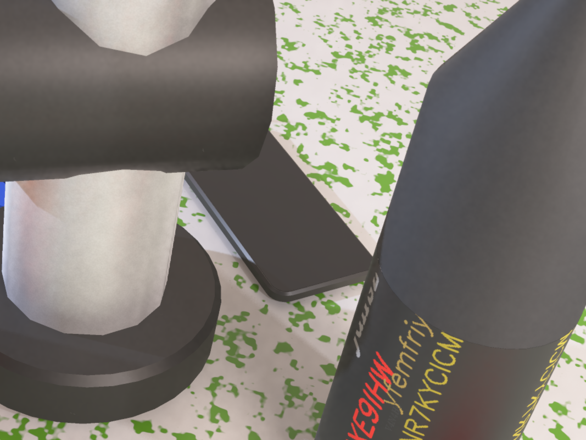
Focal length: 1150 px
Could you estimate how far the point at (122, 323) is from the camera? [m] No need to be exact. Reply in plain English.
0.57 metres from the camera.
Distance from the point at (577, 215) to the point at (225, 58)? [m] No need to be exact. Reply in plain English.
That's roughly 0.16 metres.
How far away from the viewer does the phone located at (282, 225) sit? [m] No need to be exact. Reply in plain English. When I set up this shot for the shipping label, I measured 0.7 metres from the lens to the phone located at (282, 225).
It's 0.7 metres.
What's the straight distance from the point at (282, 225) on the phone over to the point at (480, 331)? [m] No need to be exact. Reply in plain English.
It comes to 0.28 metres.
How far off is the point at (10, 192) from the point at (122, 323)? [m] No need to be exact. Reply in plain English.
I get 0.09 metres.
